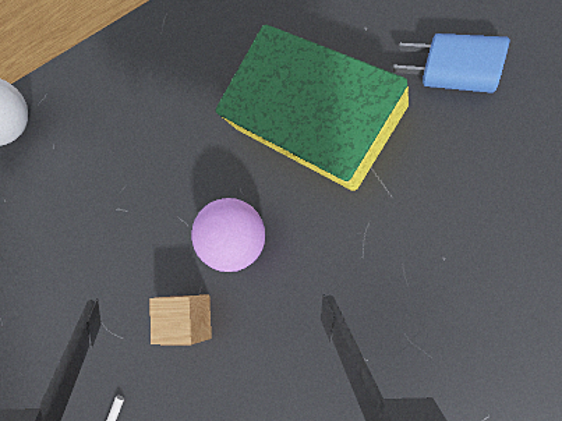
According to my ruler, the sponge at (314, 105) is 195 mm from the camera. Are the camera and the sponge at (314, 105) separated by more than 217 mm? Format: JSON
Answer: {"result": false}
